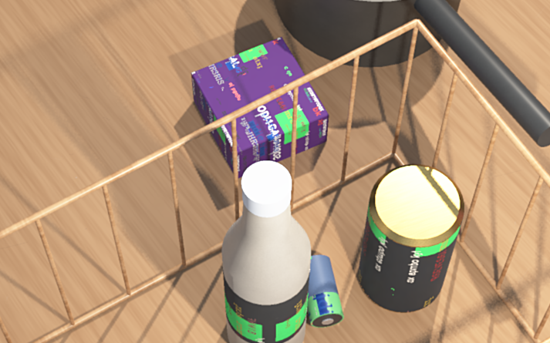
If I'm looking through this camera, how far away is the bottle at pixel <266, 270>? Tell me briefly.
31.7 inches from the camera.
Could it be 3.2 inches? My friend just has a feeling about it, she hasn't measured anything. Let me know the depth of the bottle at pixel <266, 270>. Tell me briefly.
Somewhere near 31.7 inches.
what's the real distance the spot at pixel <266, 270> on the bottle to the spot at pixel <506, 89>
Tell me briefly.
roughly 9.7 inches
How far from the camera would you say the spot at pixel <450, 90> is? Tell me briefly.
34.3 inches from the camera.
